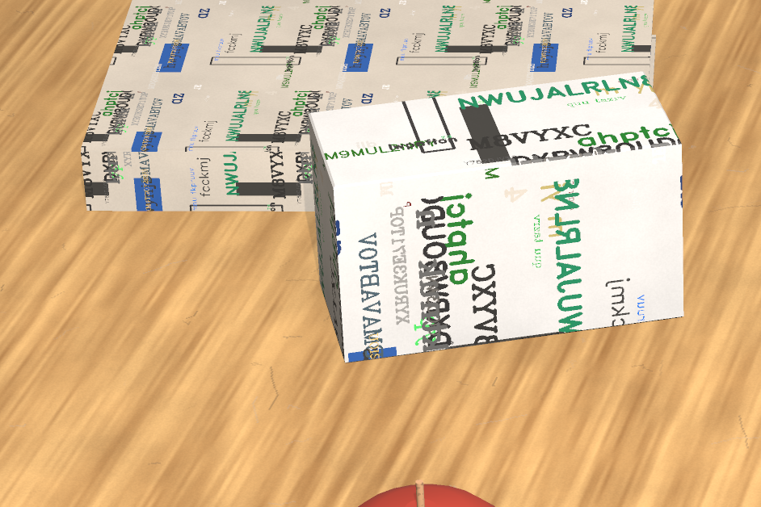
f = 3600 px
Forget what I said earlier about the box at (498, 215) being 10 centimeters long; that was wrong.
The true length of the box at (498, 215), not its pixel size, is 14 centimeters.
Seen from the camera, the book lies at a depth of 151 centimeters.
